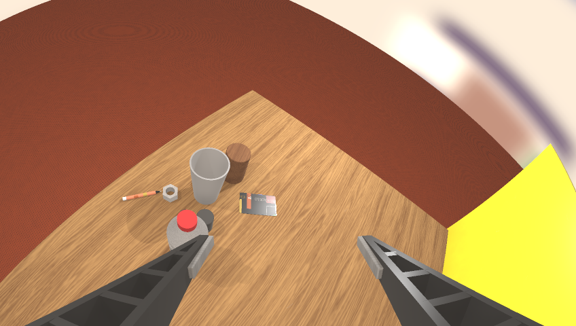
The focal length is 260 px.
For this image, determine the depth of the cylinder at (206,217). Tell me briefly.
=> About 0.476 m.
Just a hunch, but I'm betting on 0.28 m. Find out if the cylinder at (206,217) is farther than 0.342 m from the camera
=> yes
